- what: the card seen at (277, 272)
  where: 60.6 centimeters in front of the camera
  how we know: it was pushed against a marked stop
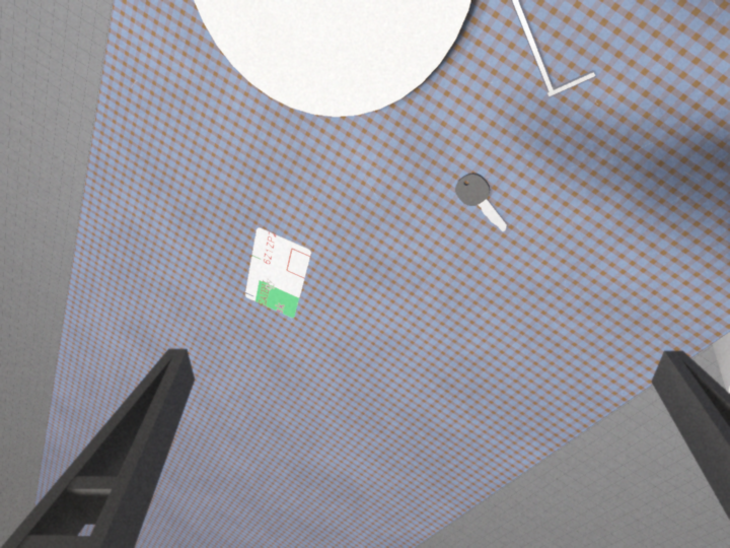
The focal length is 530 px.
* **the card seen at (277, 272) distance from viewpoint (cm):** 60.6
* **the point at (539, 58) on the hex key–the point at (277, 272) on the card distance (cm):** 34.8
